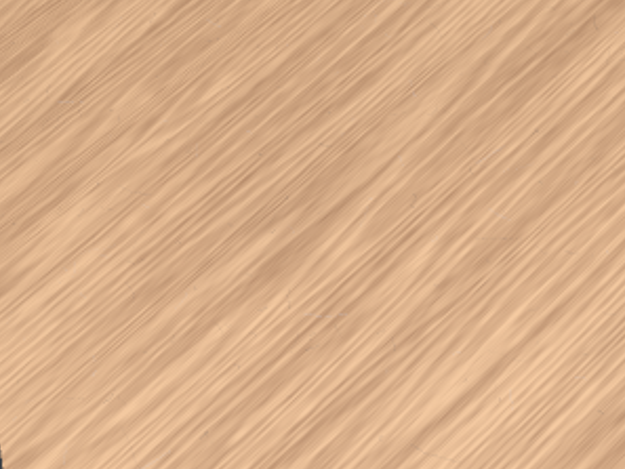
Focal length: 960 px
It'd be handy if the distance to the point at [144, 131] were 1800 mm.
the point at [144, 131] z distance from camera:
447 mm.
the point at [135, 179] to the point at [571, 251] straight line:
190 mm.
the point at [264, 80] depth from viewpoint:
449 mm.
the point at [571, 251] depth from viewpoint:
366 mm.
